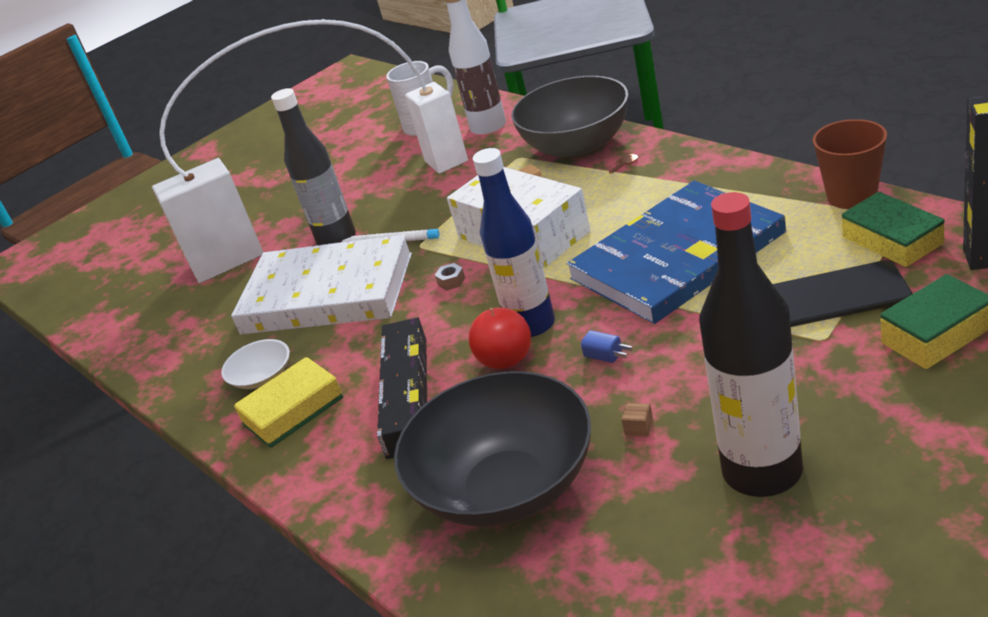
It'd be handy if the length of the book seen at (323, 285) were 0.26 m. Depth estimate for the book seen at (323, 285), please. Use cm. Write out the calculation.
True size ≈ 21.9 cm
Edges: (241, 295), (404, 275)
Apparent size = √((404 - 241)² + (295 - 275)²) = 164 px
Focal length ≈ 1090 px
Depth = focal length · true size / apparent size = 1090 · 21.9 / 164 = 145.6 cm
